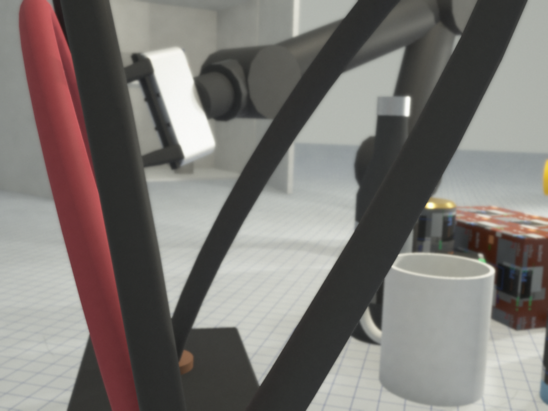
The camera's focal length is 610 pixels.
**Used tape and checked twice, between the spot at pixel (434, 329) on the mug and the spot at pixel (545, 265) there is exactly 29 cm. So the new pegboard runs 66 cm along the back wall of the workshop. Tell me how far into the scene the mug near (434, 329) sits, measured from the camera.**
roughly 53.2 cm

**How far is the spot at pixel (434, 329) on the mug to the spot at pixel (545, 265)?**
29 cm

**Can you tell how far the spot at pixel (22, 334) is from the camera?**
roughly 68.4 cm

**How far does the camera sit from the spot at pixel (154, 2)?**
roughly 254.3 cm

